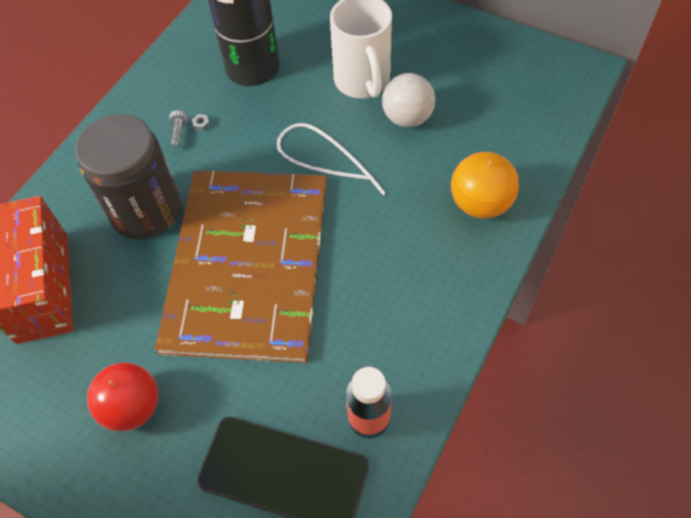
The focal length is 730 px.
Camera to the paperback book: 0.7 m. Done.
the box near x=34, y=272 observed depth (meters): 0.77
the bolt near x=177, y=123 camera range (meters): 0.95
